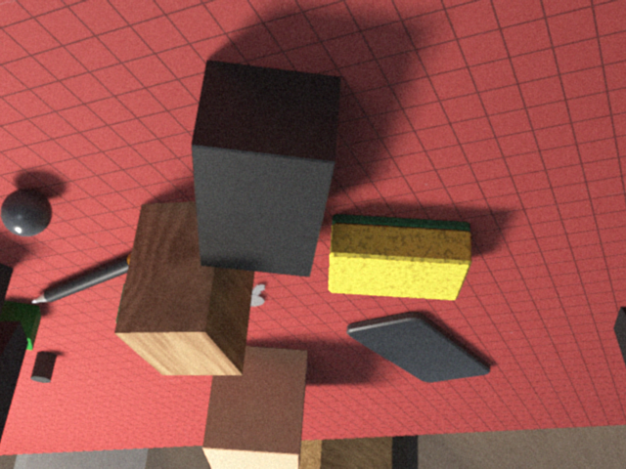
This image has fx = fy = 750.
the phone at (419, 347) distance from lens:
0.64 metres.
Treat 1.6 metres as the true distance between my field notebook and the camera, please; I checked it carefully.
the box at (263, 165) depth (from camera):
0.34 metres.
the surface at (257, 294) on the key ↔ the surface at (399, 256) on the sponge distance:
0.16 metres.
